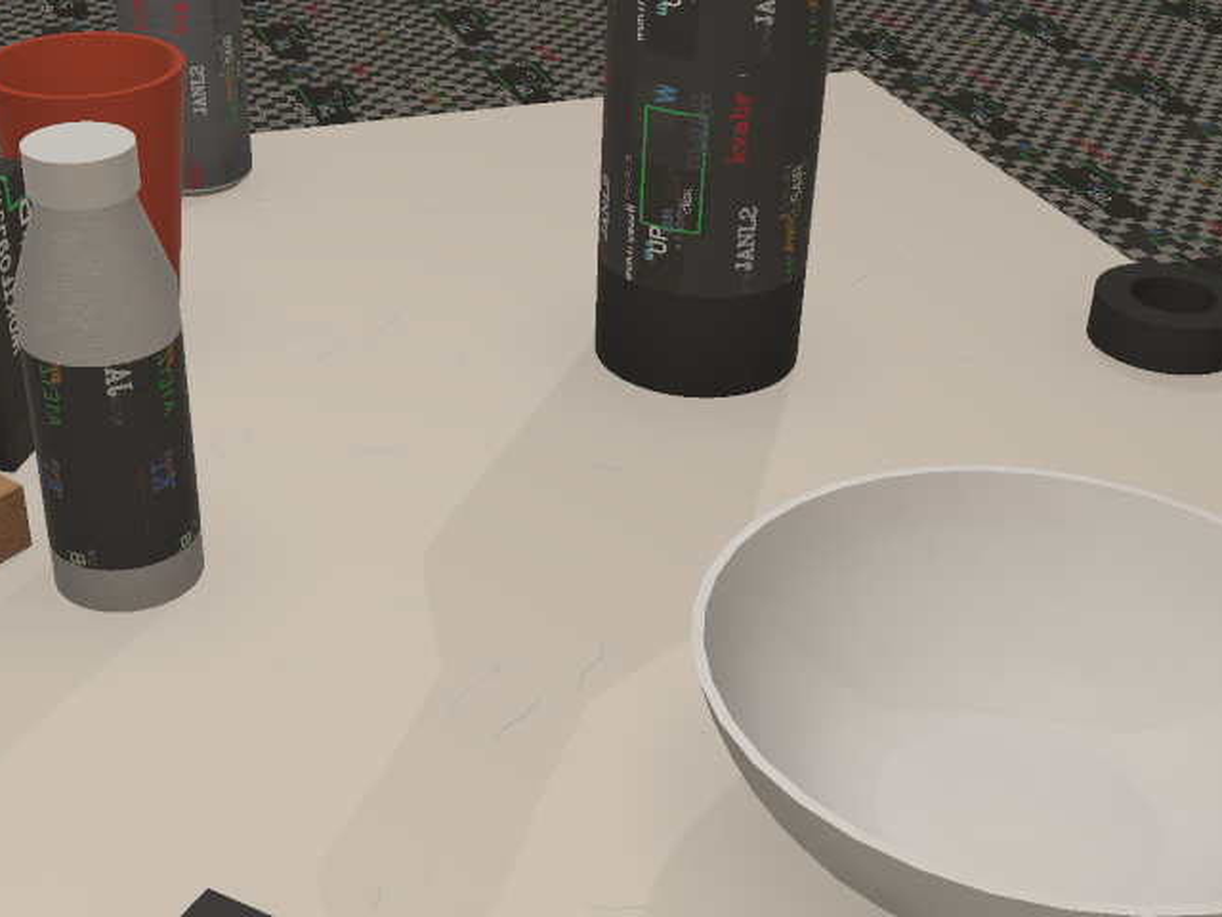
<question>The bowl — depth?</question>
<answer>49.4 centimeters</answer>
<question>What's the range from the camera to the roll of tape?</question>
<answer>66.1 centimeters</answer>
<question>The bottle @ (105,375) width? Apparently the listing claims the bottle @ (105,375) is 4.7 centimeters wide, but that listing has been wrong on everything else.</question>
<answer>4.3 centimeters</answer>
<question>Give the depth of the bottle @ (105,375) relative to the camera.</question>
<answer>49 centimeters</answer>
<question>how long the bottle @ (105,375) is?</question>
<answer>14.2 centimeters</answer>
